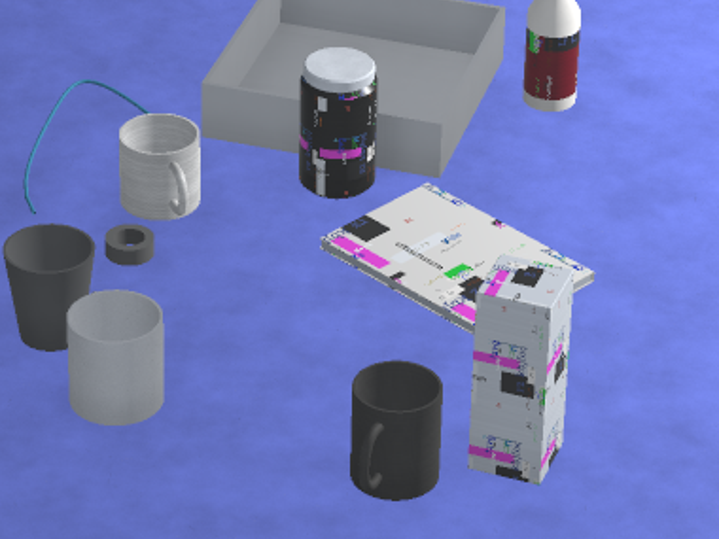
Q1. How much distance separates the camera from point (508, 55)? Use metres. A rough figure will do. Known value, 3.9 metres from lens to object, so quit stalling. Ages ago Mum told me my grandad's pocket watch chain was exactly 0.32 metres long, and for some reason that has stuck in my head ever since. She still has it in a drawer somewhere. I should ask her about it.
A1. 3.9 metres

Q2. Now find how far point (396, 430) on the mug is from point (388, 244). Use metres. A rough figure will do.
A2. about 0.4 metres

